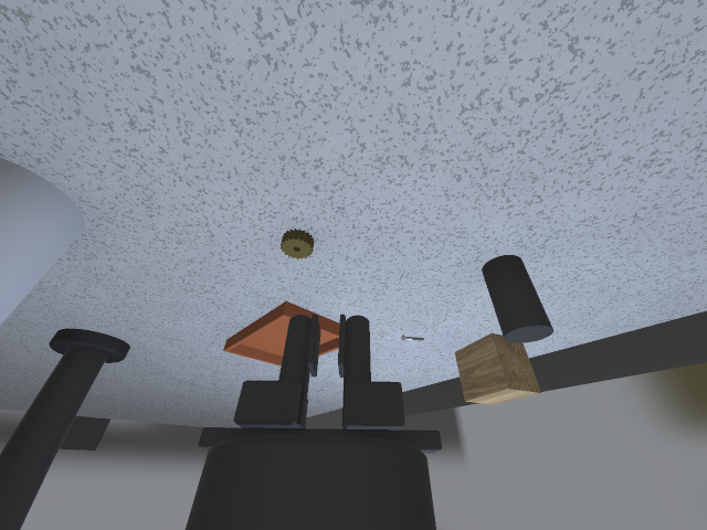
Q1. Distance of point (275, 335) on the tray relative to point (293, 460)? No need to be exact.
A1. Approximately 33 cm.

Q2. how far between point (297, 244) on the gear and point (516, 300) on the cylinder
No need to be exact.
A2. Approximately 18 cm.

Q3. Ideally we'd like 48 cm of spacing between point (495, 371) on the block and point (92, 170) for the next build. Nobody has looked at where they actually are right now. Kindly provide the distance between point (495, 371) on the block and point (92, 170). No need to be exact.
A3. Approximately 44 cm.

